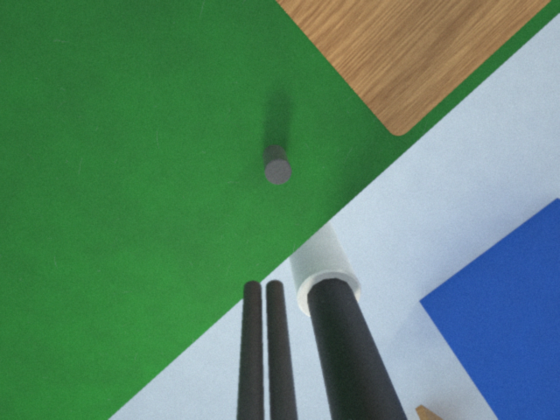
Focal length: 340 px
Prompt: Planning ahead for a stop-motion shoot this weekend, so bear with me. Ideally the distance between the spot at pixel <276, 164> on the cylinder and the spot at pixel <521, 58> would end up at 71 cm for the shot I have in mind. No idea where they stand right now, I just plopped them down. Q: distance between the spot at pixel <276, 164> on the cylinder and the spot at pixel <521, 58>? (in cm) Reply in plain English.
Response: Approximately 125.3 cm.

